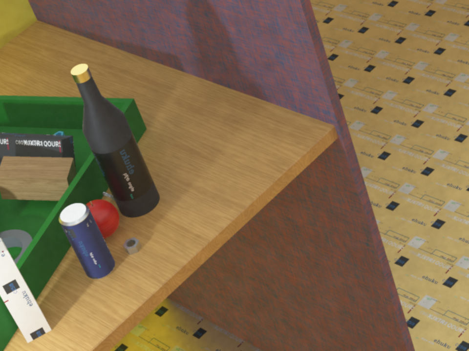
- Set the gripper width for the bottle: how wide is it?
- Width-wise, the bottle comes in at 0.07 m.
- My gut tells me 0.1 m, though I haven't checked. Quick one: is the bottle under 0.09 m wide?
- Yes.
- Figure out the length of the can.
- The longest visible dimension of the can is 0.14 m.
